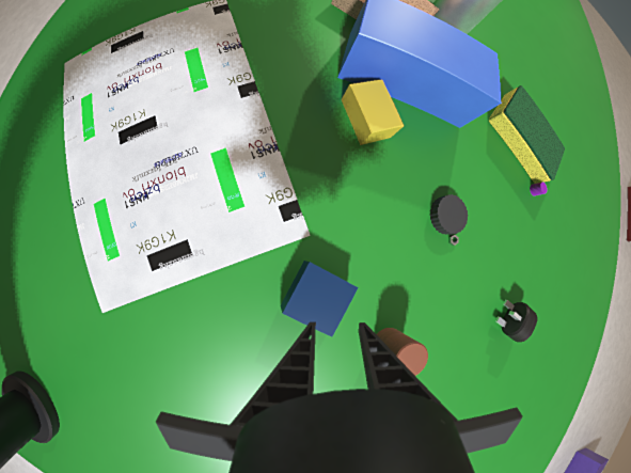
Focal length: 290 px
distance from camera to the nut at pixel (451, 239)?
26.9 cm

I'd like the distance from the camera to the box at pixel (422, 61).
20.3 cm

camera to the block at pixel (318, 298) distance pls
21.7 cm

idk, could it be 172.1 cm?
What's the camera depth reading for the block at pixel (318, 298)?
21.7 cm

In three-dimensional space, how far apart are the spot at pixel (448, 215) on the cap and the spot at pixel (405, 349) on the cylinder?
13.5 cm

